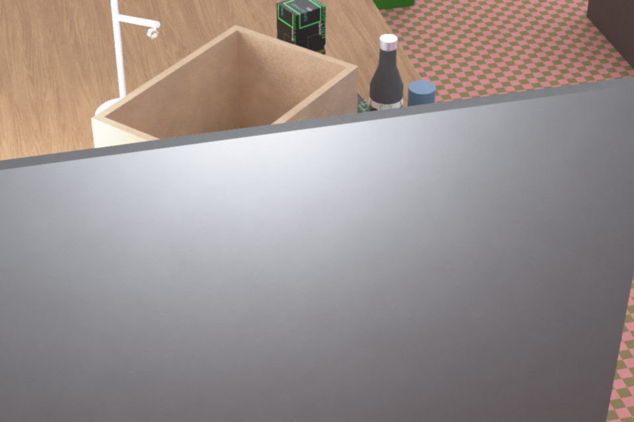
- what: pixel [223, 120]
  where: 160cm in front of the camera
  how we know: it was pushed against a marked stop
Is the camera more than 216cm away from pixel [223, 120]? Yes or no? no
